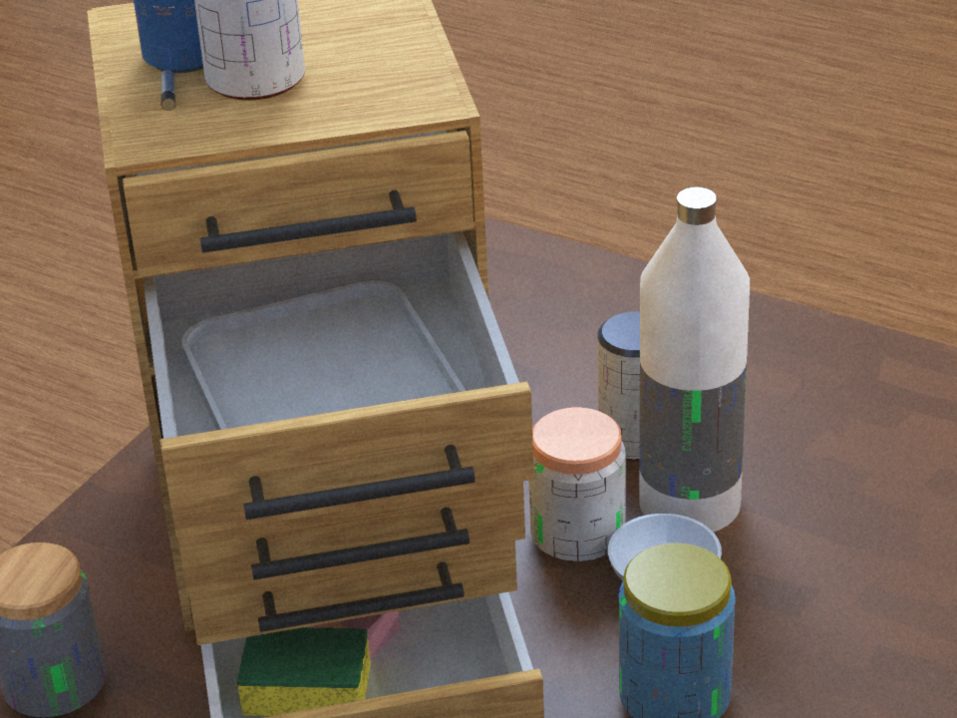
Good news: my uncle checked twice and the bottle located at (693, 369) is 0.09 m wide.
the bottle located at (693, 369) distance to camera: 1.75 m.
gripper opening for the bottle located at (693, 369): 0.09 m.
